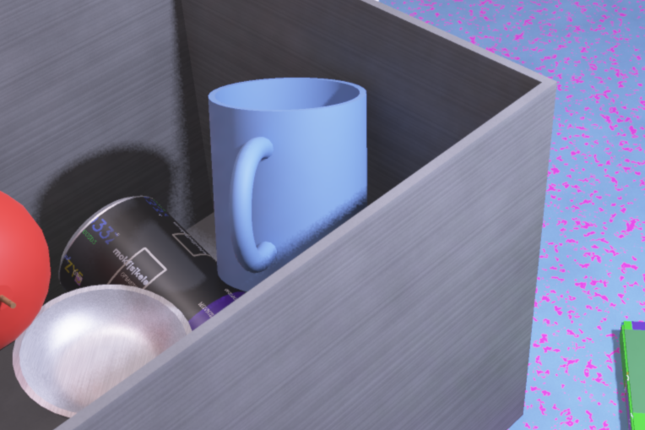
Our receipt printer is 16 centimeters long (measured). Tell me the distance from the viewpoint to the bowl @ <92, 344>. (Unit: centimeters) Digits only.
52.9

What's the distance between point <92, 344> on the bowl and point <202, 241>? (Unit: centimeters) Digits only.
20.8

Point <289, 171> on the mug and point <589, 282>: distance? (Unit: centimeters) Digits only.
26.3

